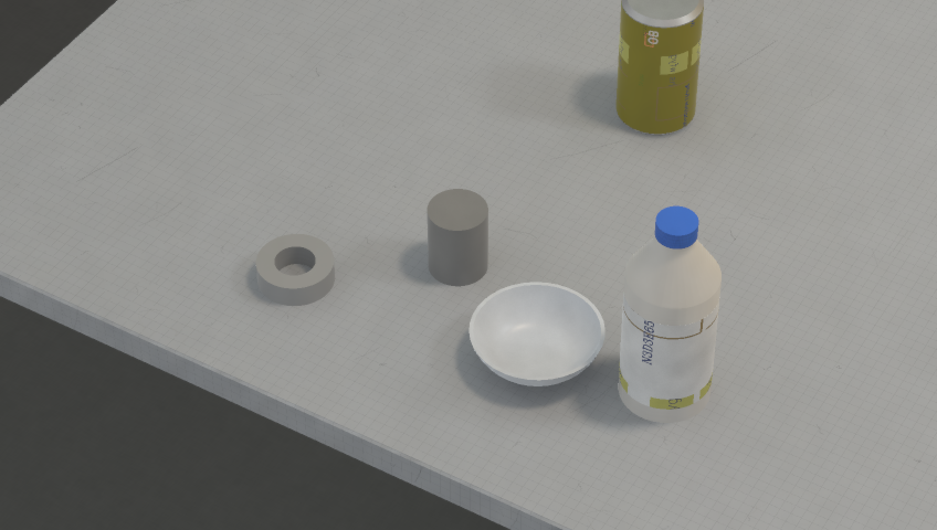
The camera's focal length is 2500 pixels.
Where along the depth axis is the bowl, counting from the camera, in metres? 1.9 meters.
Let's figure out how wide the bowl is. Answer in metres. Maybe 0.1 meters.
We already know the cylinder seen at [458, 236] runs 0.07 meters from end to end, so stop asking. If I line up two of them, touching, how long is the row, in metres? Going by the figure you gave, it's 0.14 meters.
